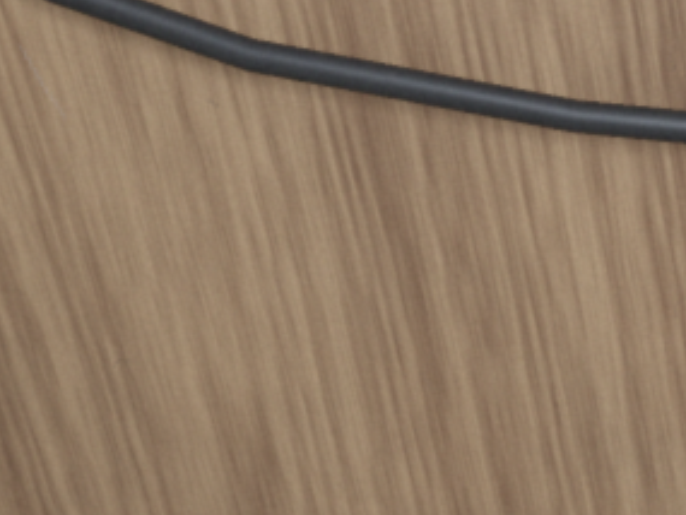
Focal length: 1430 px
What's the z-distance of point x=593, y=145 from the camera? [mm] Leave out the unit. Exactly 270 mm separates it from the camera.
270
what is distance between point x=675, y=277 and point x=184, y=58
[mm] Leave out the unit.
104
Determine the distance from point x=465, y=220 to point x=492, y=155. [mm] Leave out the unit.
14
